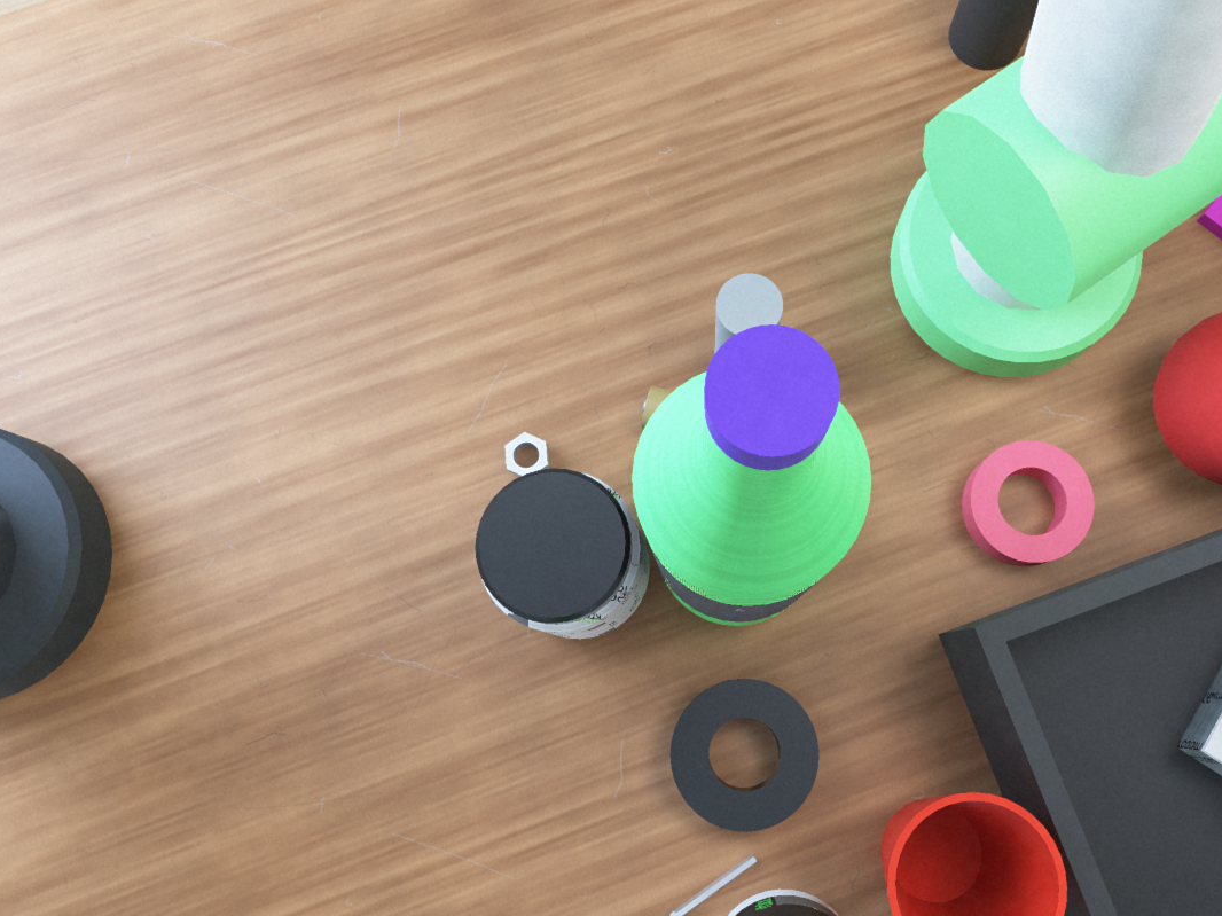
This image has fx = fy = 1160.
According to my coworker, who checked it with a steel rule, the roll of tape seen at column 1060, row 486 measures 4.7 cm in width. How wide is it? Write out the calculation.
True size ≈ 4.7 cm, as given
So the width is 4.7 cm.
